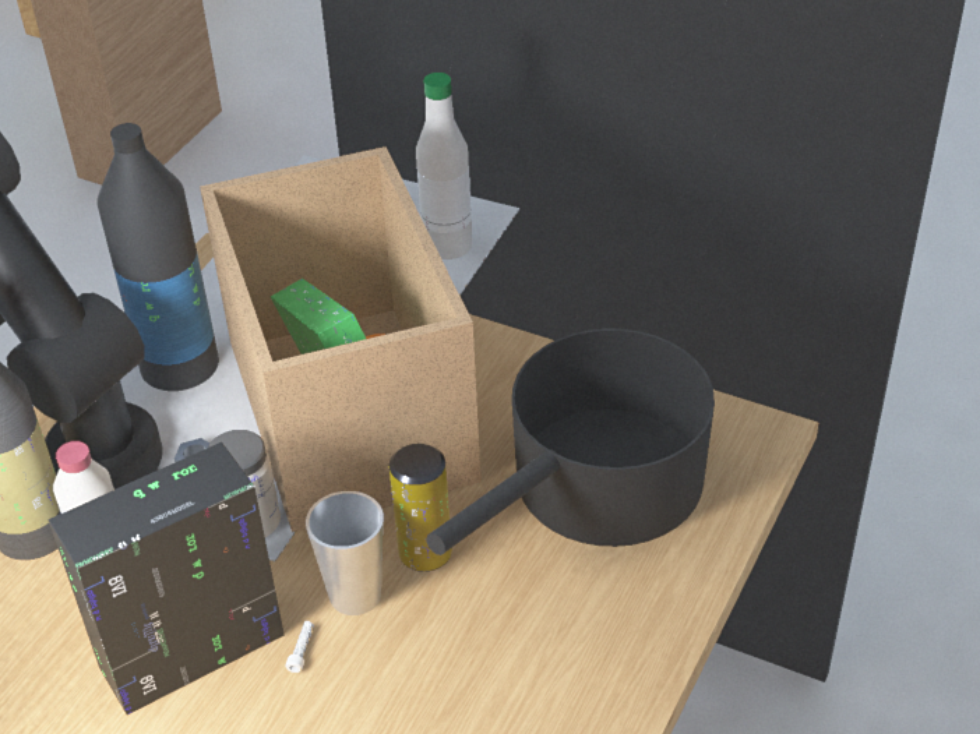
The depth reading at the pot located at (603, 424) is 1.69 m.
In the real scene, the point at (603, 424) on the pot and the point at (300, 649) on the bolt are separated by 0.42 m, point to point.
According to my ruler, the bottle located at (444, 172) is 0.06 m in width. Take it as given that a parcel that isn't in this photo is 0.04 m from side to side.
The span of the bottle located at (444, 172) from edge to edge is 0.06 m.
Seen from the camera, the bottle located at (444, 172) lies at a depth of 1.88 m.
